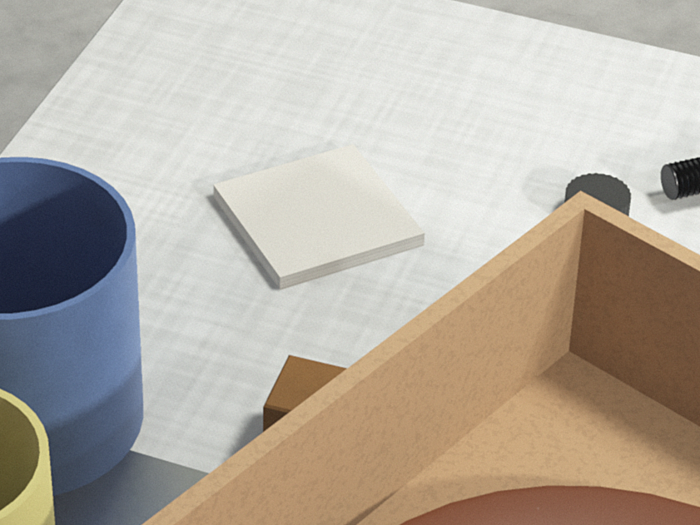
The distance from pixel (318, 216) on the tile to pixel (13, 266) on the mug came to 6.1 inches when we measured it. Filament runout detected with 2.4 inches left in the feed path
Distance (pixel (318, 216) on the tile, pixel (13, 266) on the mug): 6.1 inches
